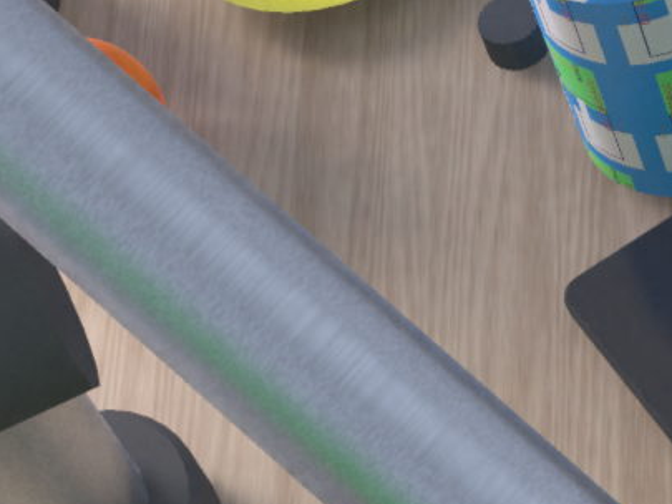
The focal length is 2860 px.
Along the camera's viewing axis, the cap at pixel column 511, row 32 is 115.4cm out.
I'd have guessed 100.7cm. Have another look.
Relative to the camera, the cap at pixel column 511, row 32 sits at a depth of 115.4cm.
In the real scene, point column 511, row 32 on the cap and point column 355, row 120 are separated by 7.4cm, point to point.
